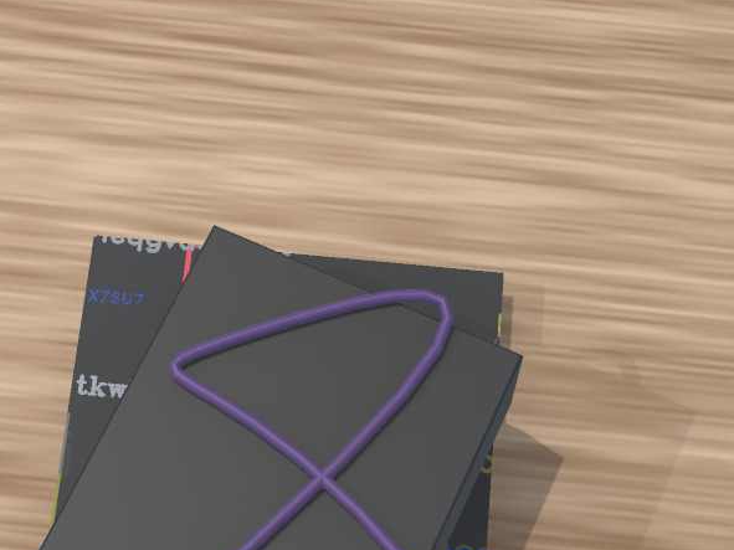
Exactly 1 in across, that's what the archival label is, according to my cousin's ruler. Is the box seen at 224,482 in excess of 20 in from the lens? Yes
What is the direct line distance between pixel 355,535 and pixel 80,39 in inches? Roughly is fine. 8 in
